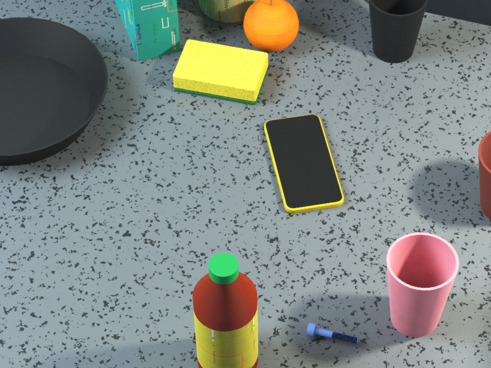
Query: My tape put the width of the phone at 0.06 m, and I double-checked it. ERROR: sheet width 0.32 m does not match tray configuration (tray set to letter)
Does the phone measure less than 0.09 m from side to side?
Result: yes
